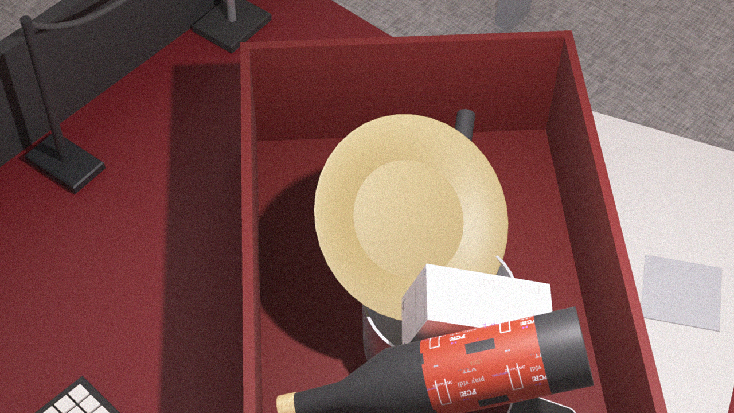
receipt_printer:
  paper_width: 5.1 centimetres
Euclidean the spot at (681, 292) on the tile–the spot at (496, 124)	32.4 centimetres
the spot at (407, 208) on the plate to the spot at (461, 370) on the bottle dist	25.9 centimetres
